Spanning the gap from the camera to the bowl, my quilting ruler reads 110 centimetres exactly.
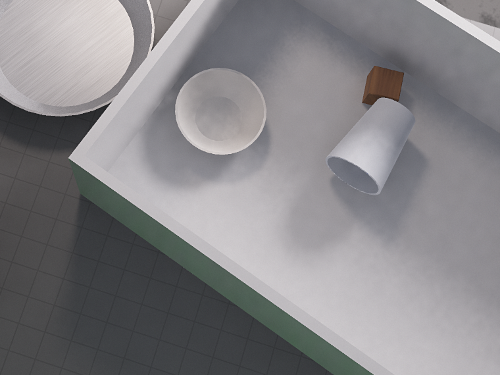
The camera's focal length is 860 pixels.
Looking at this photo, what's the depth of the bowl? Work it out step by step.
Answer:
Depth ≈ 110.0 cm (from the question)
No estimate is needed, so the answer is 110.0 cm.
